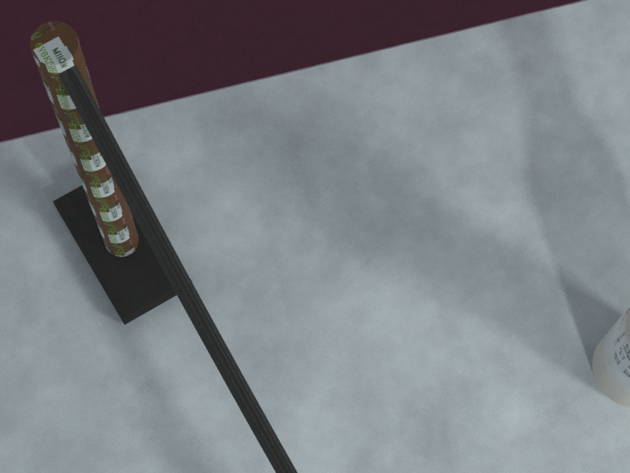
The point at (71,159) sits 114.8 cm from the camera.
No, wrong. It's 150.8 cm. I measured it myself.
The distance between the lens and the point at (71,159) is 150.8 cm.
